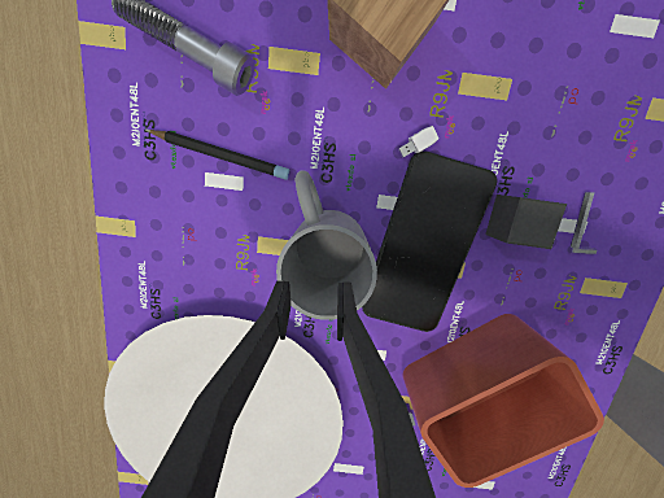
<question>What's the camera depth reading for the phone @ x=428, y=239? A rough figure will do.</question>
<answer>26 centimeters.</answer>
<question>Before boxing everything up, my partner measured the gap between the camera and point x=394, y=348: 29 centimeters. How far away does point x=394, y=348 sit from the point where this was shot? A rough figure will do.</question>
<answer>29 centimeters.</answer>
